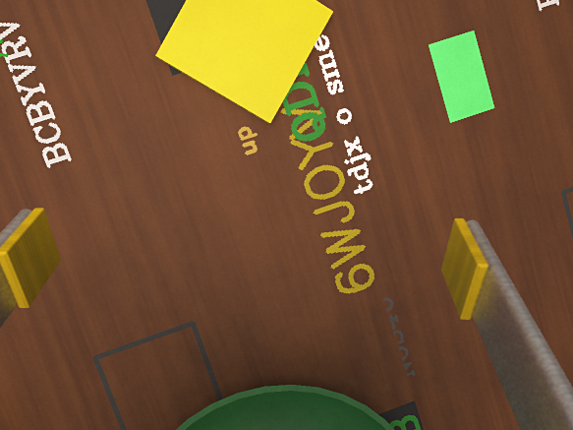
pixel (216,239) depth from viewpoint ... 23.6cm
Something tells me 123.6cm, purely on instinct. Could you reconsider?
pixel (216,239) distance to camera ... 23.6cm
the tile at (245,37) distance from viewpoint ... 22.3cm
